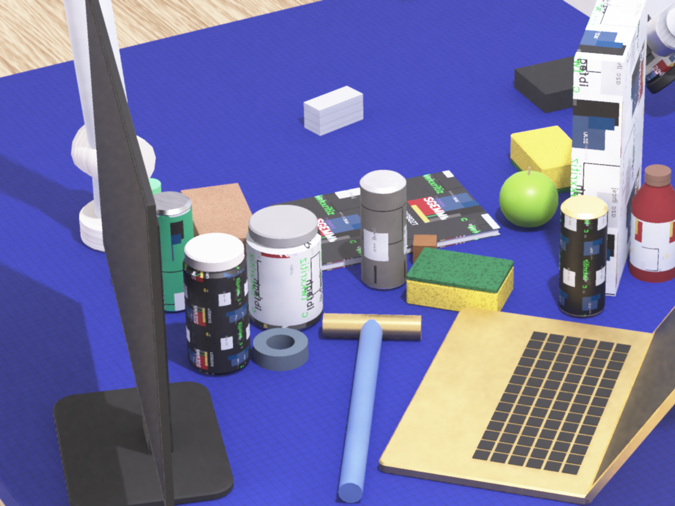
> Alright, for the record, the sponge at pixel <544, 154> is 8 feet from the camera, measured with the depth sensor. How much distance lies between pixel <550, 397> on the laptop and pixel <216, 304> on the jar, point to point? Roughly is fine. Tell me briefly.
It comes to 1 foot.
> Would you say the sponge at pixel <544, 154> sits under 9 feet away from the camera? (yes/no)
Yes.
